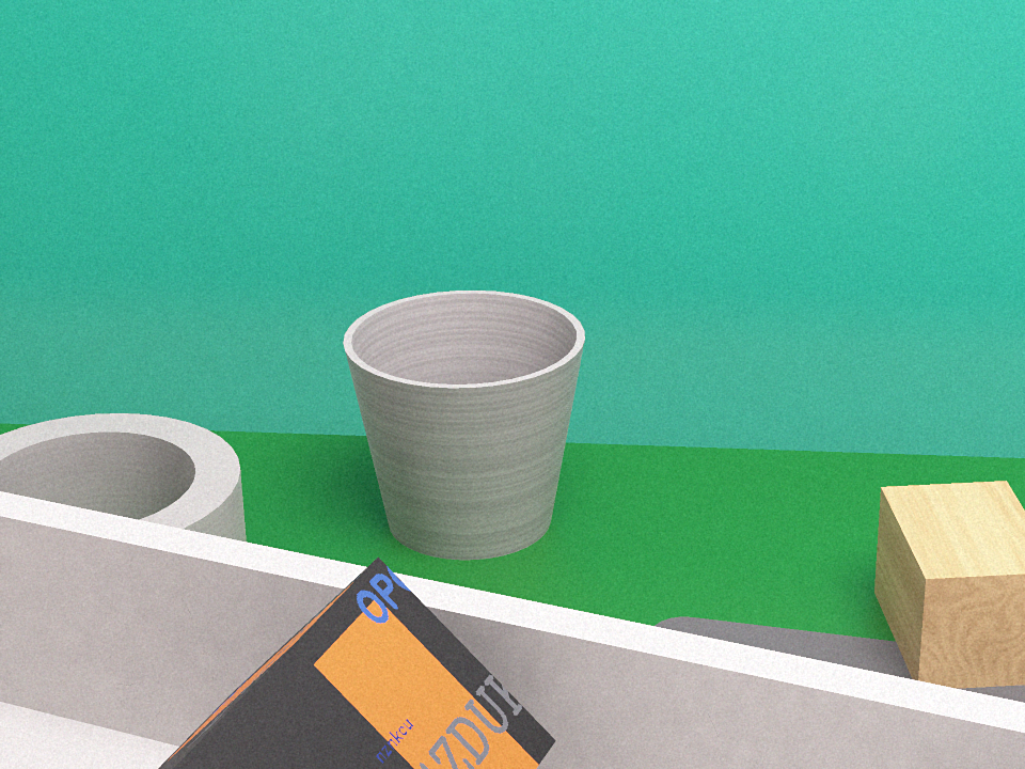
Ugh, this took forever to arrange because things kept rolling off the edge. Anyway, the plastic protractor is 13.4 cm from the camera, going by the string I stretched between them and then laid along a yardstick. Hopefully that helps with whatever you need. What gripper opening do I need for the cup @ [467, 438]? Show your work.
Depth ≈ 77.5 cm
Edge pixels: (369, 448), (573, 397)
Span in pixels = √((573 − 369)² + (448 − 397)²) = 210 px
Focal length ≈ 2110 px
Real span = depth × span in pixels ÷ focal length = 77.5 × 210 ÷ 2110 = 7.7 cm
